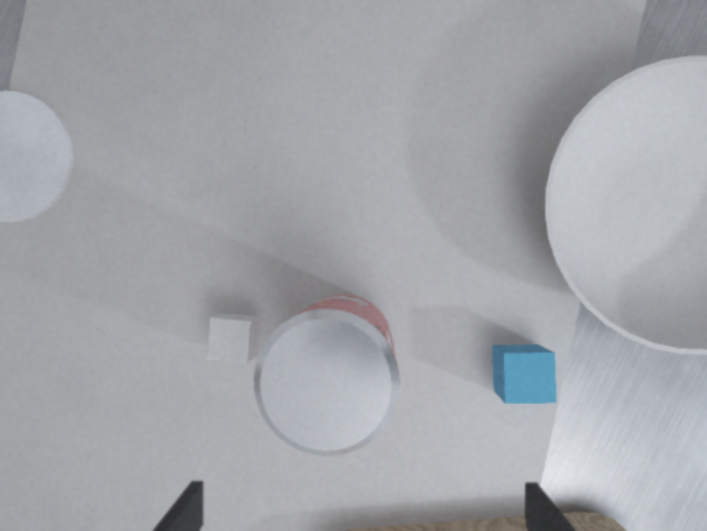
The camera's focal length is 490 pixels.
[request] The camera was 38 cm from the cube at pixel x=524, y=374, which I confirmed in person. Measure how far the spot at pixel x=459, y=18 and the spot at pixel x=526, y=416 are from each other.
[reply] 35 cm
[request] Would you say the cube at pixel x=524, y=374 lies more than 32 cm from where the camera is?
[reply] yes
